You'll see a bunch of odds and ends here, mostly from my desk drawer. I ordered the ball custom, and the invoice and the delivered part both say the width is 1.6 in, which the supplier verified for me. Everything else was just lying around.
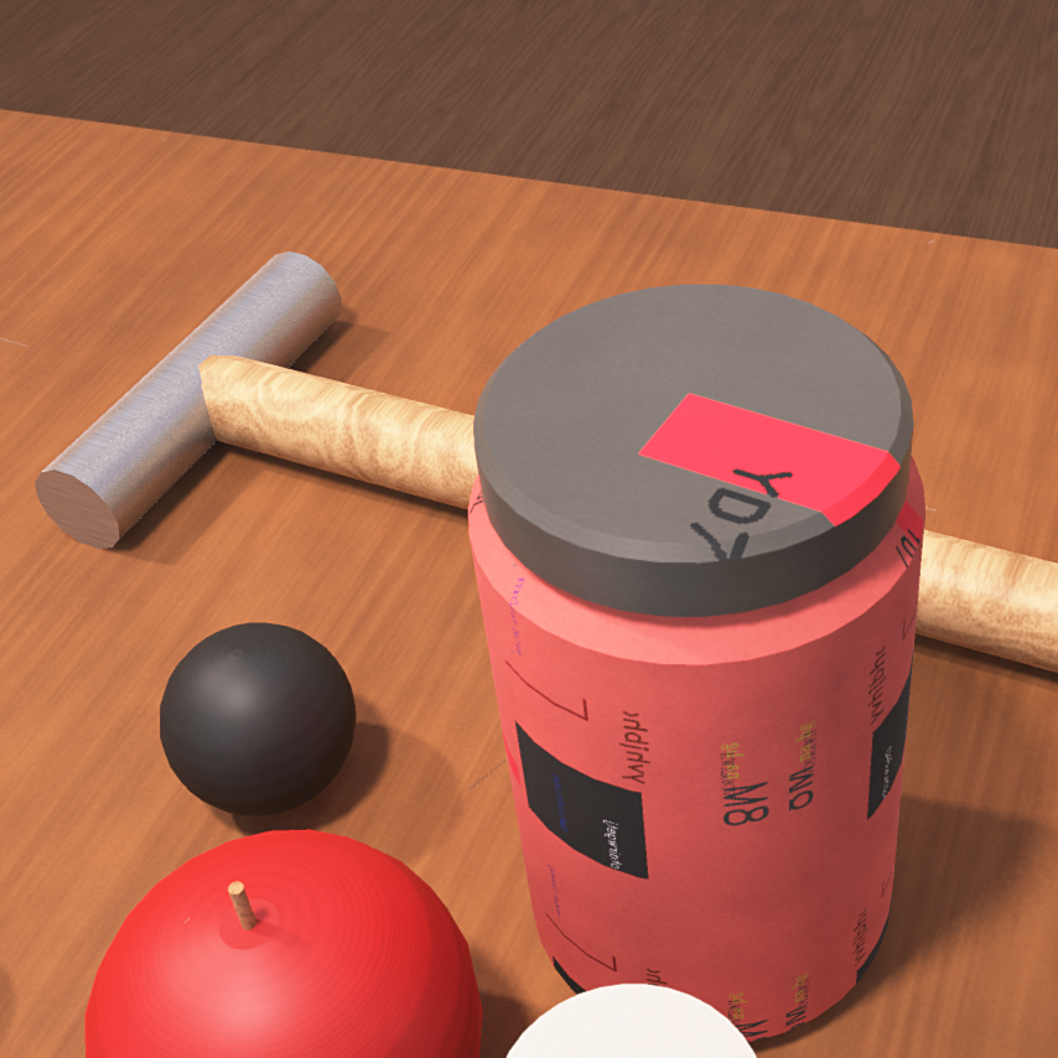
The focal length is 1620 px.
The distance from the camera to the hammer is 16.6 in.
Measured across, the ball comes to 1.6 in.
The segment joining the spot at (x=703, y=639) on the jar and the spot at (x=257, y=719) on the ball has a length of 5.3 in.
